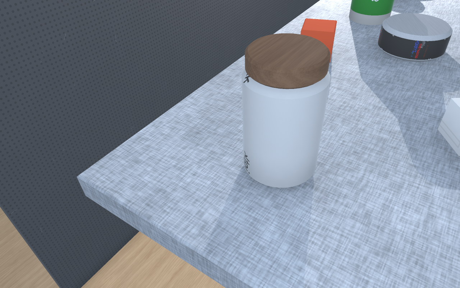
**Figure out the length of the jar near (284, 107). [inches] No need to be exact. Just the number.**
5

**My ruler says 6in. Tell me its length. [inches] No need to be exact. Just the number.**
6

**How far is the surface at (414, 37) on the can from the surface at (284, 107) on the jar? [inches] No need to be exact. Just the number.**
15

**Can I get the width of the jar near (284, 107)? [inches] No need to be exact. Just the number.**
3

